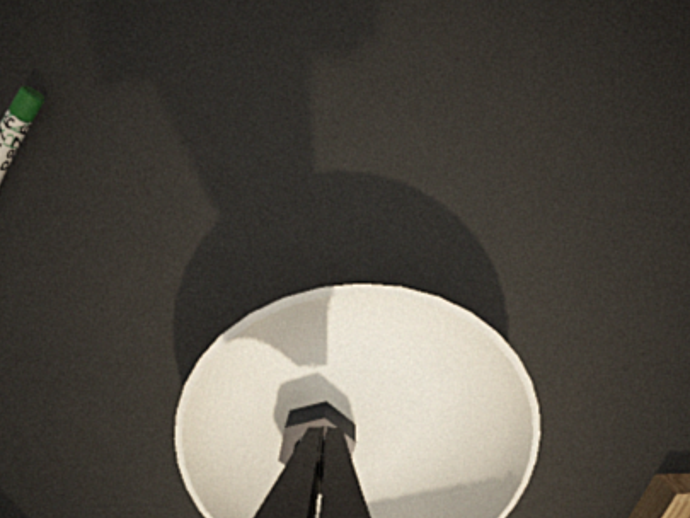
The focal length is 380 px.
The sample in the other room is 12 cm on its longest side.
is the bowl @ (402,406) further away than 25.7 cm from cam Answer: No.
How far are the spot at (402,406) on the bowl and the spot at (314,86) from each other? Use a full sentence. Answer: The straight-line distance between the spot at (402,406) on the bowl and the spot at (314,86) is 15.1 cm.
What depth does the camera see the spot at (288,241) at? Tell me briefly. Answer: The depth of the spot at (288,241) is 16.5 cm.
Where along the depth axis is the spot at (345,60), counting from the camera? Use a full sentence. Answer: The z-distance from the camera to the spot at (345,60) is 15.7 cm.
